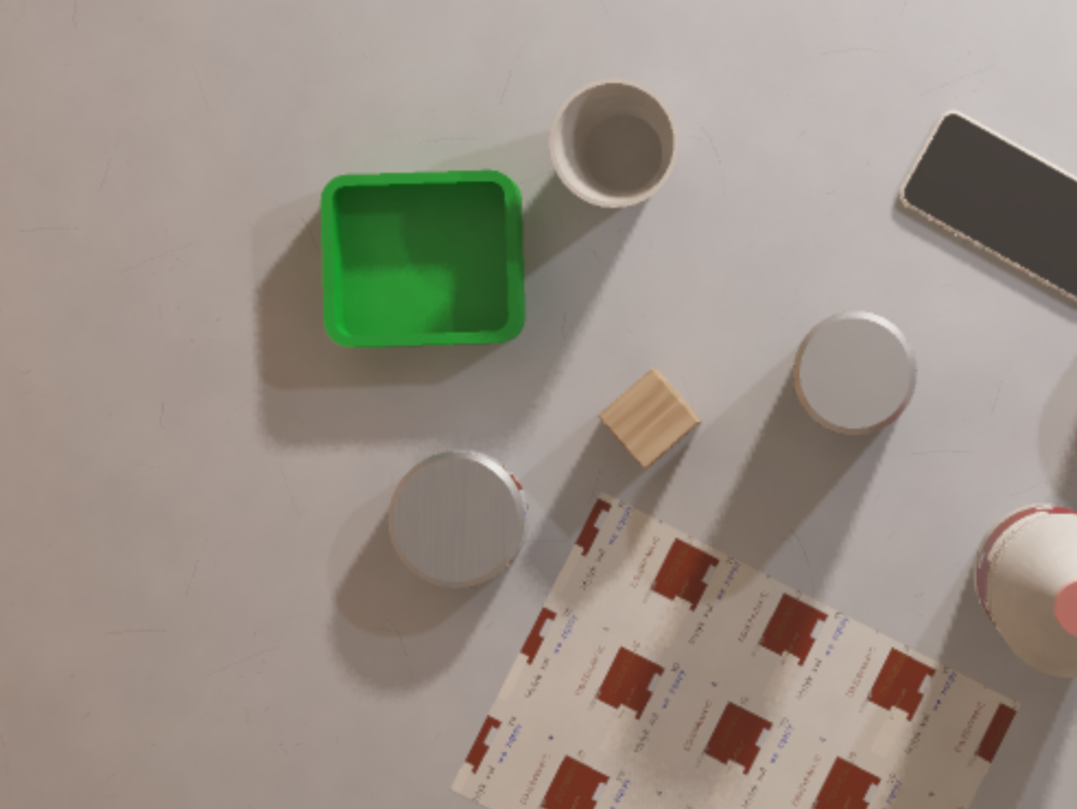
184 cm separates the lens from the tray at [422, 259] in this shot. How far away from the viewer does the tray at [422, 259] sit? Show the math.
Depth ≈ 184.0 cm (from the question)
Answer: 184.0 cm
